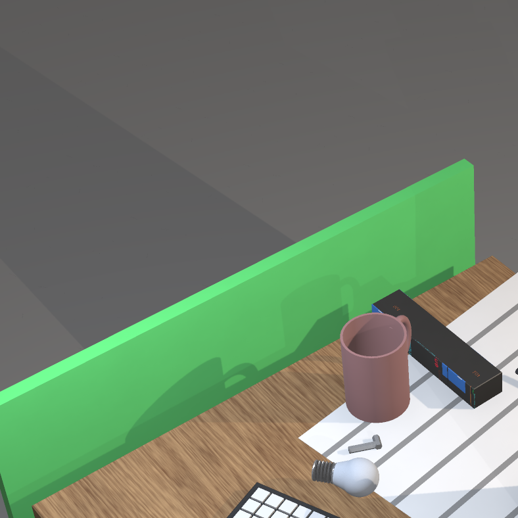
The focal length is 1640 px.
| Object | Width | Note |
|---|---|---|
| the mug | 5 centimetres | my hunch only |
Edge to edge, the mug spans 8 centimetres.
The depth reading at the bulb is 189 centimetres.
